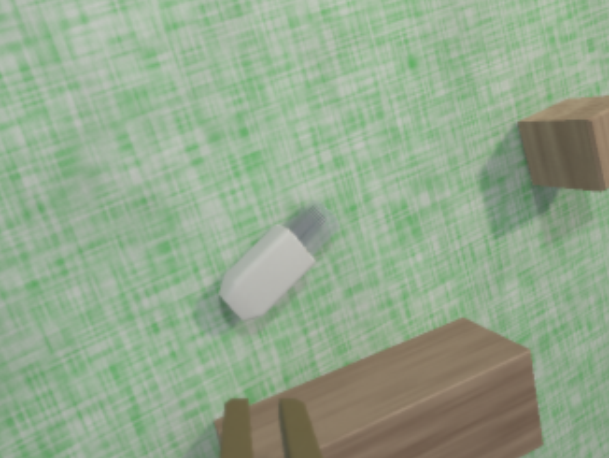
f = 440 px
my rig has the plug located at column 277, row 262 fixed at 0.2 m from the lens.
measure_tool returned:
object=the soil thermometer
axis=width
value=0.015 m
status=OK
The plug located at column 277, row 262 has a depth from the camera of 0.2 m.
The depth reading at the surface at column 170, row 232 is 0.191 m.
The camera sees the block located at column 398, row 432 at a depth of 0.214 m.
